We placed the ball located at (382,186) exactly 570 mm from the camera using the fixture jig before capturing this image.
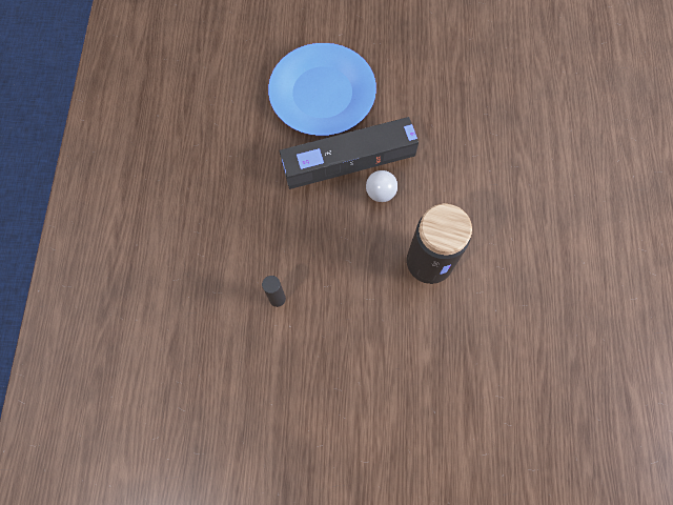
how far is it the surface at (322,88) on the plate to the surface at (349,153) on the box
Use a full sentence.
The 3D distance between the surface at (322,88) on the plate and the surface at (349,153) on the box comes to 103 mm.
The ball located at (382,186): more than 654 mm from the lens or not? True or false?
False
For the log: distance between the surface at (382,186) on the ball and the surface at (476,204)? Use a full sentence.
Measured in 3D, the distance from the surface at (382,186) on the ball to the surface at (476,204) is 104 mm.
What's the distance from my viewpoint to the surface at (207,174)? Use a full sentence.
Seen from the camera, the surface at (207,174) lies at a depth of 610 mm.
